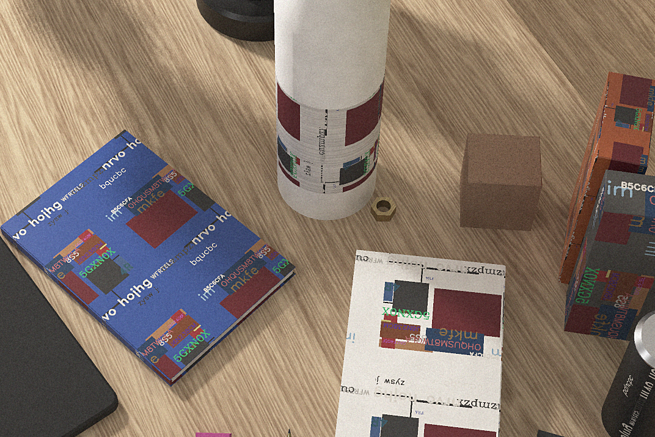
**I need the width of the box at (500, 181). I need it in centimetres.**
7 centimeters

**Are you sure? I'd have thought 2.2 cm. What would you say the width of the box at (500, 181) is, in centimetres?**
7 centimeters

